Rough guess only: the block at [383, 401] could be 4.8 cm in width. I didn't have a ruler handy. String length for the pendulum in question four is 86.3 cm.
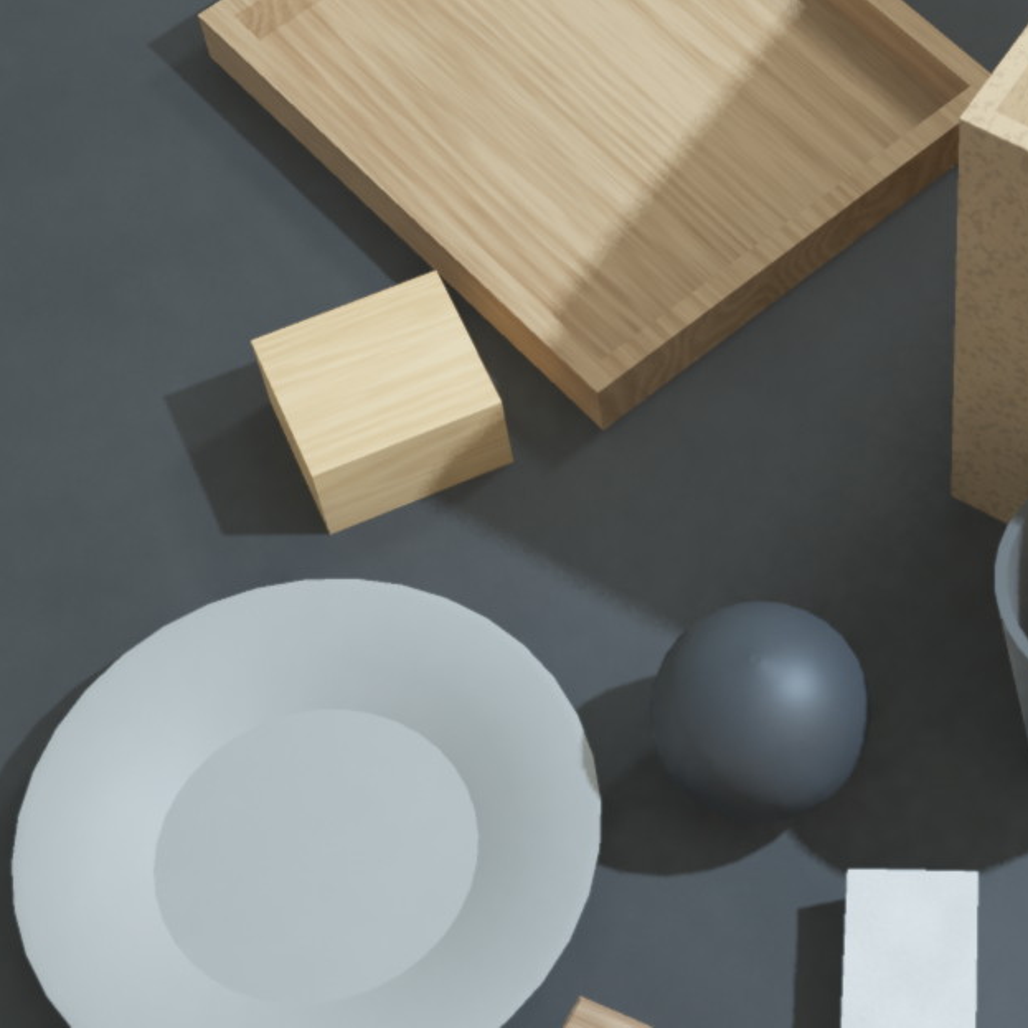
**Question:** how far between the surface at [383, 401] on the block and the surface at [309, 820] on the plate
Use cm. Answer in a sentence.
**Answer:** A straight line from the surface at [383, 401] on the block to the surface at [309, 820] on the plate would be 11.6 cm long.

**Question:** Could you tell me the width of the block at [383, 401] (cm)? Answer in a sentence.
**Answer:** The physical width of the block at [383, 401] comes out to 5.6 cm.

